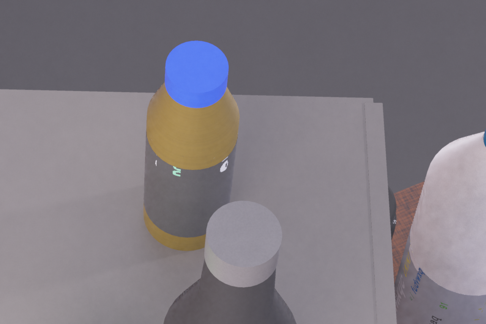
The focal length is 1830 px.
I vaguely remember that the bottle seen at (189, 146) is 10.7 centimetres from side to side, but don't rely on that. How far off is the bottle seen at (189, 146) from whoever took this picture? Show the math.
Real size: about 4.5 cm
Edges: (145, 142), (235, 149)
Size in the image = sqrt((235 - 145)^2 + (149 - 142)^2) = 90 px
Distance = focal length * real size / size in the image = 1830 * 4.5 / 90 = 91.5 cm
